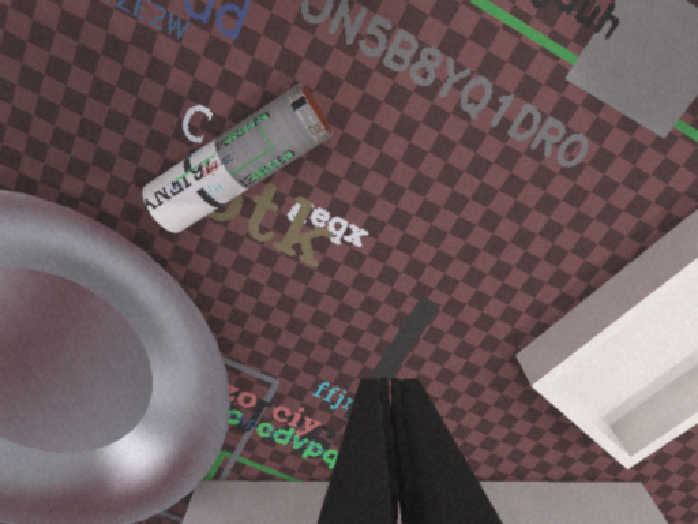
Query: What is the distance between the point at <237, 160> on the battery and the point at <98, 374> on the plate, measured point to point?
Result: 128 millimeters
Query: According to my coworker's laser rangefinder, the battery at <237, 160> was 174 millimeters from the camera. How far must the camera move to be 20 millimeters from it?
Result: 154 millimeters
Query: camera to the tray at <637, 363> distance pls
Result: 227 millimeters
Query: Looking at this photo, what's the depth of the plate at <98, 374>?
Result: 230 millimeters
